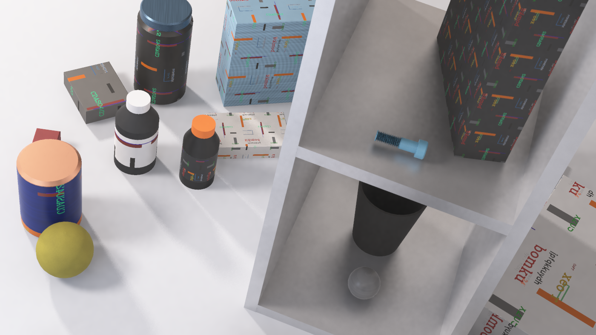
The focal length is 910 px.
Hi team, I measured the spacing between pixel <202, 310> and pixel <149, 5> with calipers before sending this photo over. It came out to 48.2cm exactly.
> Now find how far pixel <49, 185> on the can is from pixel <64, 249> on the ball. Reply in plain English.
The straight-line distance between pixel <64, 249> on the ball and pixel <49, 185> on the can is 8.9cm.
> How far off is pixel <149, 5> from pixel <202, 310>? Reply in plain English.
The 3D distance between pixel <202, 310> and pixel <149, 5> comes to 48.2cm.
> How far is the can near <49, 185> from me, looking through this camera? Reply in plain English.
The distance between the lens and the can near <49, 185> is 122.1cm.
